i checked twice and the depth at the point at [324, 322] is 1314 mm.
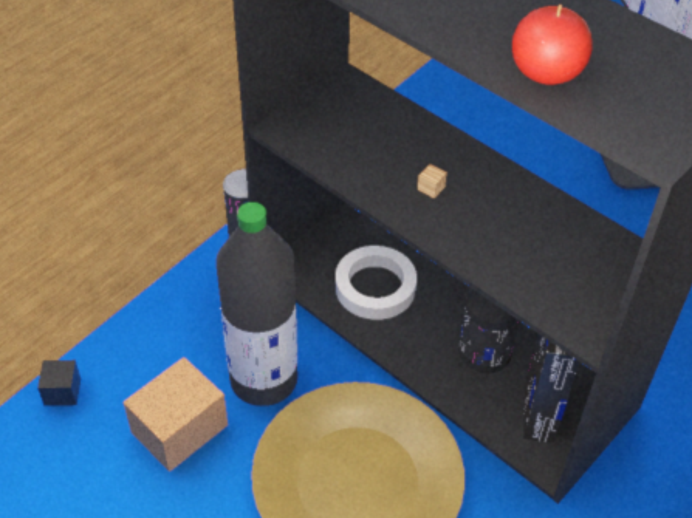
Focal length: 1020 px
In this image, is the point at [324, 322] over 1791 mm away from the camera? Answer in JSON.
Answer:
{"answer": false}
